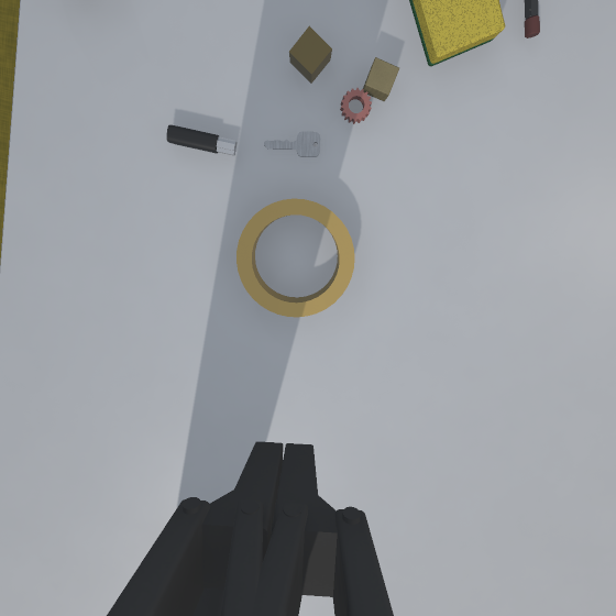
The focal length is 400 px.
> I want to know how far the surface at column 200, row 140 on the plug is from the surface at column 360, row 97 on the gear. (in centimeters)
13.7 centimeters
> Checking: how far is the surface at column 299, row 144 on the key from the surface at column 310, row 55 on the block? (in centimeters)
6.5 centimeters
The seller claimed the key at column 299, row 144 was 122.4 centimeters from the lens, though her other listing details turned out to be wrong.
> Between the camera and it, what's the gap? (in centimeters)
34.5 centimeters
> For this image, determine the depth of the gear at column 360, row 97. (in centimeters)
33.1 centimeters
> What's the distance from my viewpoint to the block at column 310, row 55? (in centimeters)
31.1 centimeters
